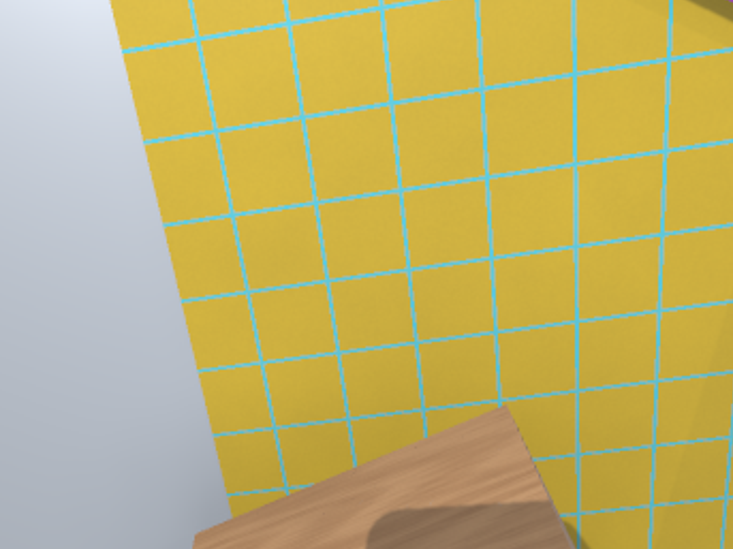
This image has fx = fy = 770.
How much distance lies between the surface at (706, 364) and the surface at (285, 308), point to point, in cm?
The 3D distance between the surface at (706, 364) and the surface at (285, 308) comes to 9.6 cm.
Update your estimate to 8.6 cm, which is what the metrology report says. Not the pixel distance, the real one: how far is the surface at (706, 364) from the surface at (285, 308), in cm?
The vector from the surface at (706, 364) to the surface at (285, 308) has a length of 8.6 cm.
